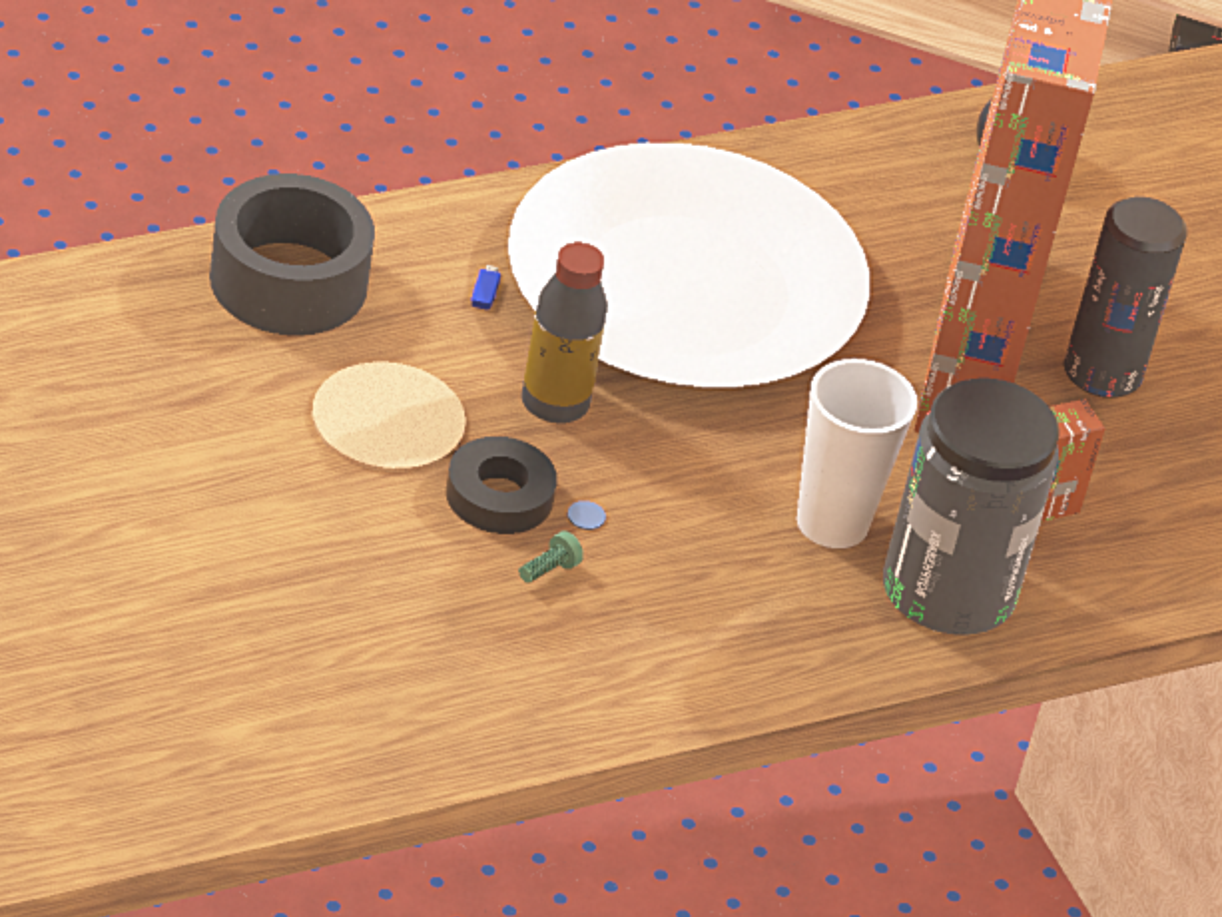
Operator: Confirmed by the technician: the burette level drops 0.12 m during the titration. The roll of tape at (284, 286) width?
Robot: roughly 0.1 m
